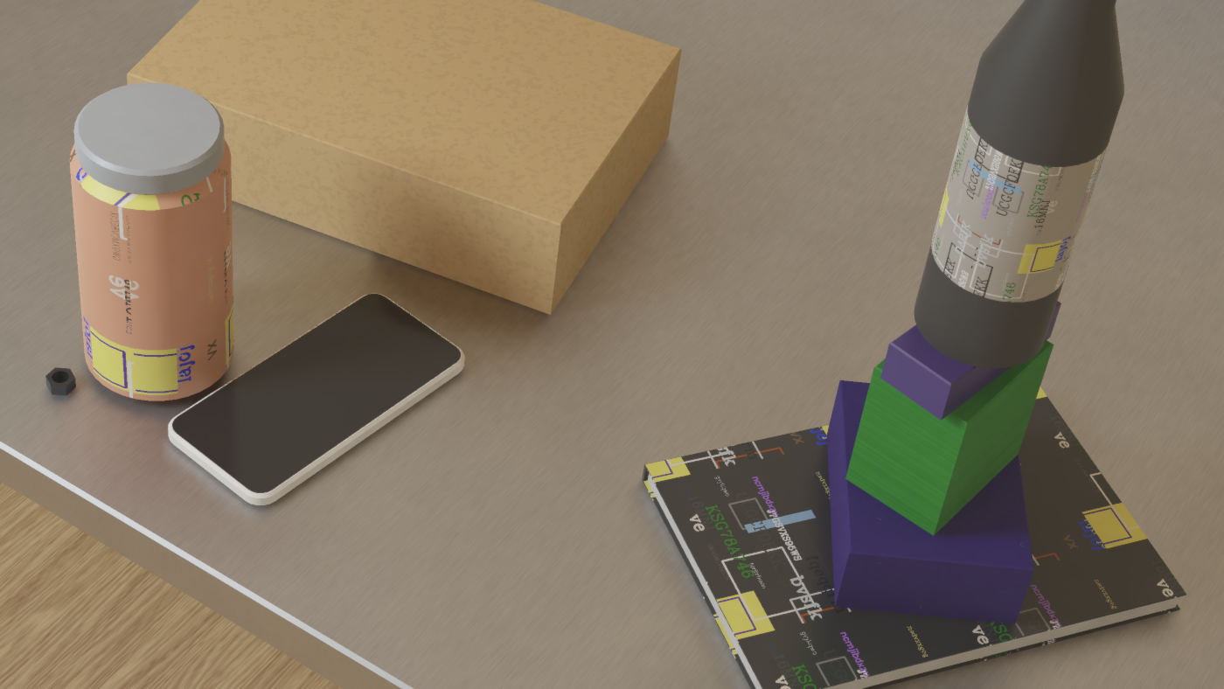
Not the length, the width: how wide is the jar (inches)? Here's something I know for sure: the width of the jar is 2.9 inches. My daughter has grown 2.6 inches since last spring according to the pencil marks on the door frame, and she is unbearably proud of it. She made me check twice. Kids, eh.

2.9

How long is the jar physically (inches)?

6.4

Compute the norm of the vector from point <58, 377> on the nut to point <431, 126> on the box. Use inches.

9.5

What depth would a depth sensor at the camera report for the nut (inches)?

45.7

